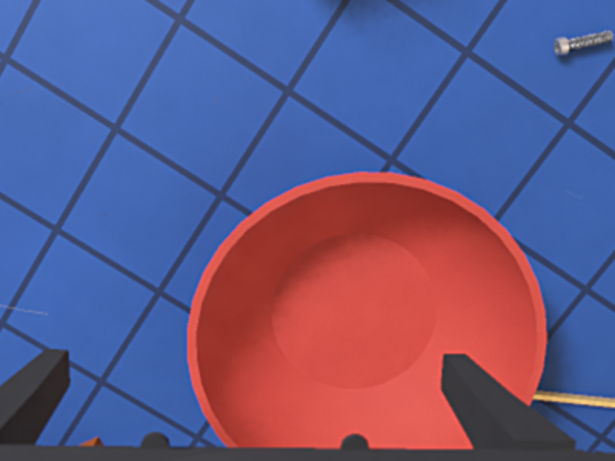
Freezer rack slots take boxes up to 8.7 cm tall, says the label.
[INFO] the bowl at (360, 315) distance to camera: 24.3 cm
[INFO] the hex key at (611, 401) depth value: 25.7 cm
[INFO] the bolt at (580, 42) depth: 22.2 cm
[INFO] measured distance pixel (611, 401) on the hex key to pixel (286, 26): 19.4 cm
